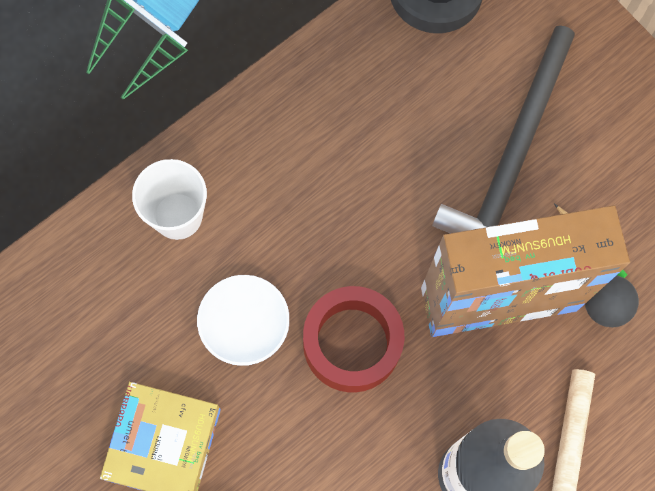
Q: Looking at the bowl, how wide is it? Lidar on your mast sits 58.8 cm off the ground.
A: 9.8 cm
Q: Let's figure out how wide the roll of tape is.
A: 10.6 cm
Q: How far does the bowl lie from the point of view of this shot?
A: 124.2 cm
